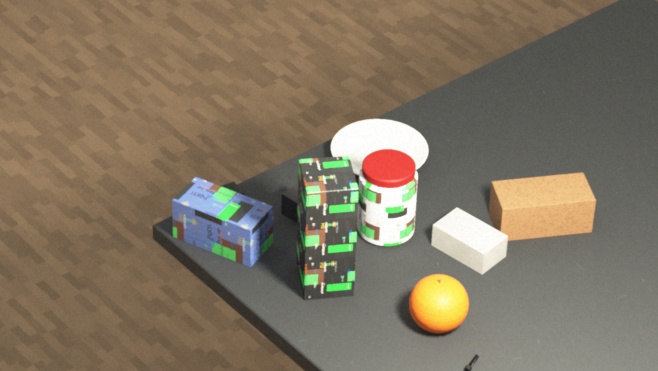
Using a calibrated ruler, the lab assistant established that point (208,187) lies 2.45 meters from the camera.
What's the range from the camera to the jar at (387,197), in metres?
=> 2.41
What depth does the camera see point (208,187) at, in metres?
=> 2.45
